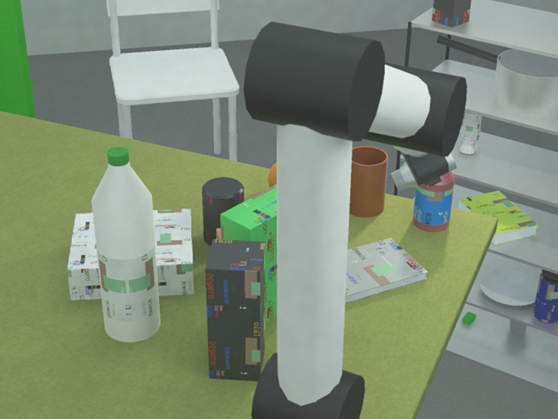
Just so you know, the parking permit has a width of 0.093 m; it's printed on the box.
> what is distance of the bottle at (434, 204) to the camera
1.8 m
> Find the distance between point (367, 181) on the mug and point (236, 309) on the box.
0.5 m
